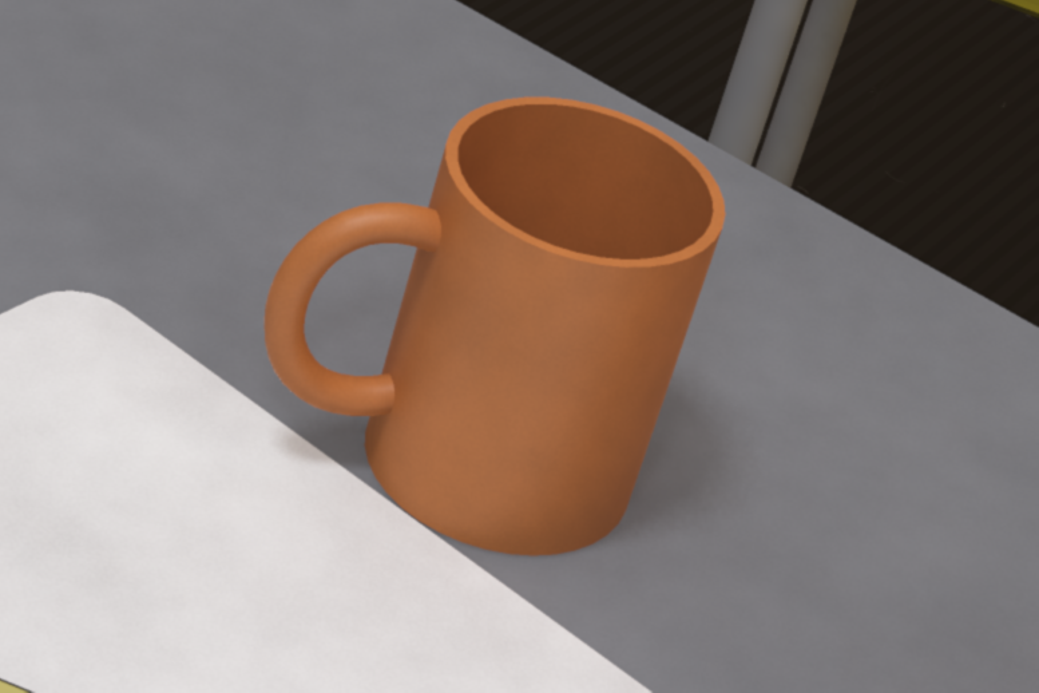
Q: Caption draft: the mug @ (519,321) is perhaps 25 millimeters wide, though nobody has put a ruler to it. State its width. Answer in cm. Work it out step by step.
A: Depth ≈ 84.4 cm
Opposite edges: (296, 243), (671, 371)
Span in the image = √((671 - 296)² + (371 - 243)²) = 396 px
Focal length ≈ 3500 px
True span = depth × span in the image / focal length = 84.4 × 396 / 3500 = 9.5 cm
